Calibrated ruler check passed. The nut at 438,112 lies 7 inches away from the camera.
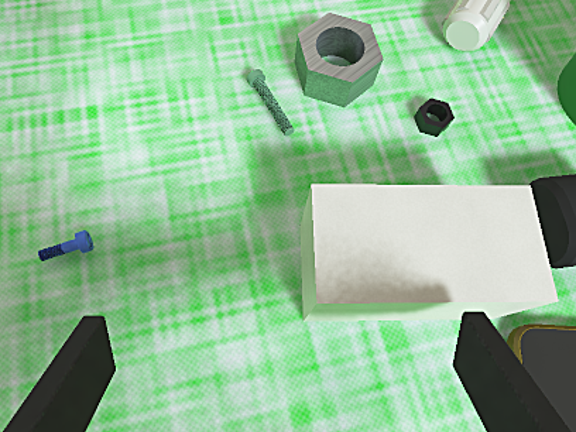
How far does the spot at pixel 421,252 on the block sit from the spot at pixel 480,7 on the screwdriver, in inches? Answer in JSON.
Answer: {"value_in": 4.7}
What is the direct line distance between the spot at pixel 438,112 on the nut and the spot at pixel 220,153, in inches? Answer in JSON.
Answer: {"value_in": 3.6}
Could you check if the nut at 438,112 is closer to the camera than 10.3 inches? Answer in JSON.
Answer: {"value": true}
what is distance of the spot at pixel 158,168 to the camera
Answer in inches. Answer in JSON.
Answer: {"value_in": 6.4}
